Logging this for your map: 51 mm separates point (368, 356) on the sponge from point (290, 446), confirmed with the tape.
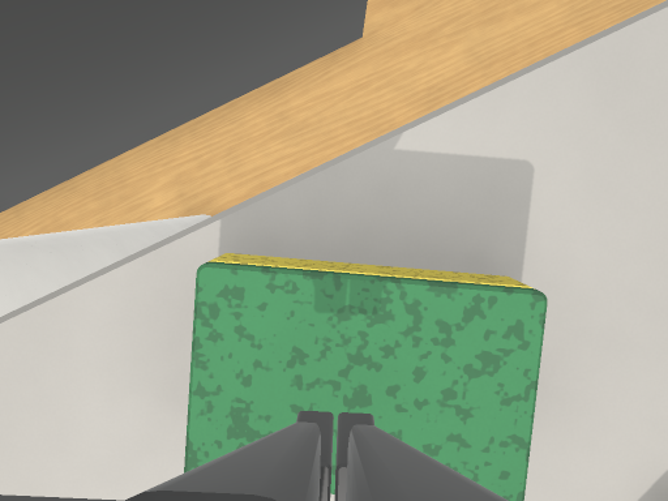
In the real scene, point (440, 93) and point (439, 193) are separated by 873 mm, point to point.
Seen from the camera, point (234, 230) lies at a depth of 166 mm.
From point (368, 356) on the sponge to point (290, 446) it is 51 mm.
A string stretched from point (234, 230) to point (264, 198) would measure 12 mm.
